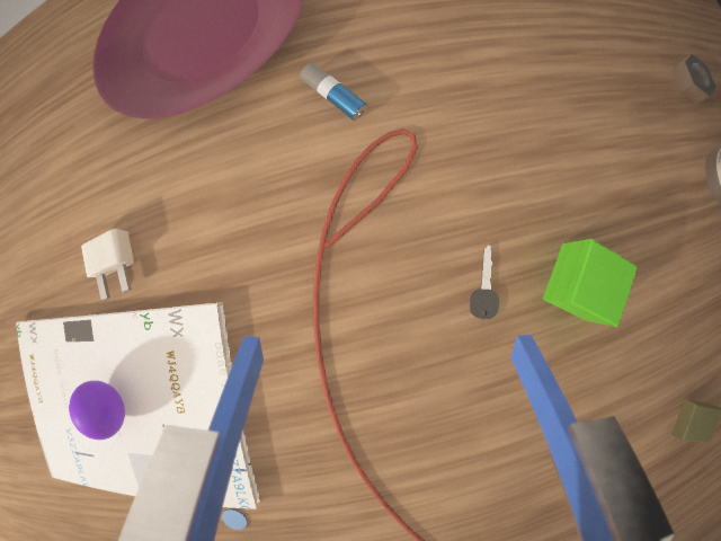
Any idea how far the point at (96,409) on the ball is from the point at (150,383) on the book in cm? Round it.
4 cm
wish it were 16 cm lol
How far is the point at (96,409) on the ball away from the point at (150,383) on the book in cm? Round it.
4 cm
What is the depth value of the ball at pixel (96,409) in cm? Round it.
19 cm
